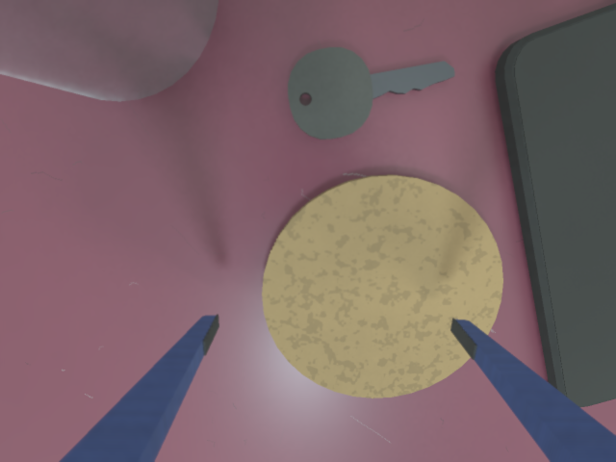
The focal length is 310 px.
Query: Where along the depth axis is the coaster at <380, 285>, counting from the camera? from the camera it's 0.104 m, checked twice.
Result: 0.104 m
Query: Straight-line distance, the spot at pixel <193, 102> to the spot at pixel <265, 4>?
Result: 0.034 m
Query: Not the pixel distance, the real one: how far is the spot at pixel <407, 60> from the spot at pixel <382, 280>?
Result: 0.068 m
